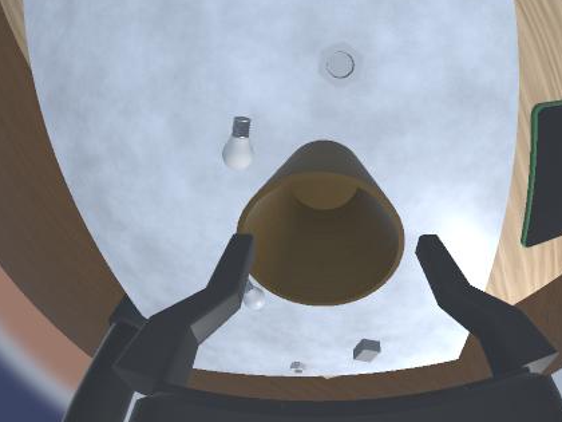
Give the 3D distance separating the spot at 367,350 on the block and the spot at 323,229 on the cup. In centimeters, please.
About 18.4 cm
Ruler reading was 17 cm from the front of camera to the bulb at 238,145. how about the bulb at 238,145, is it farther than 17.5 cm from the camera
Nope
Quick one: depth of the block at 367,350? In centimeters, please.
About 26.7 cm
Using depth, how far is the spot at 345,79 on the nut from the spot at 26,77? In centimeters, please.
About 194.9 cm
